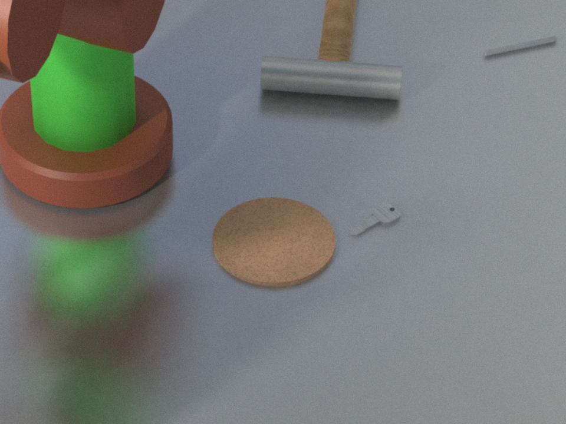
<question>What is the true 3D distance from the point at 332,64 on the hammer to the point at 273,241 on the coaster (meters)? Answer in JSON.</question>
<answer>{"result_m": 0.19}</answer>
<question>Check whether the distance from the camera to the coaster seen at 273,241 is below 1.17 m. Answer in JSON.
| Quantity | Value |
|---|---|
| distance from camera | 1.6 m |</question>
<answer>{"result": false}</answer>
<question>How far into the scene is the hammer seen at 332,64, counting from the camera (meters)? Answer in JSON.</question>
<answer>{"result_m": 1.72}</answer>
